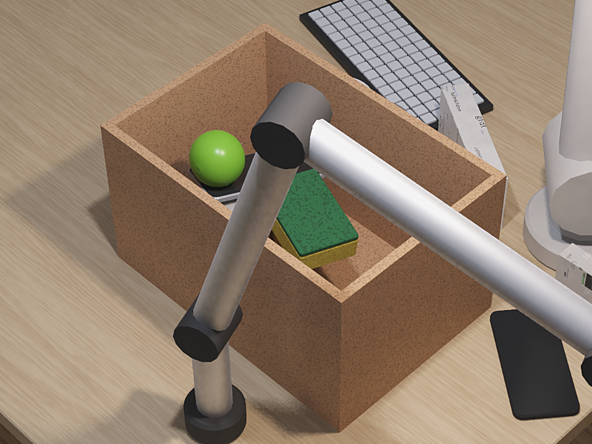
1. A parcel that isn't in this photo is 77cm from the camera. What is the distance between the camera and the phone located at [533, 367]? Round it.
176cm
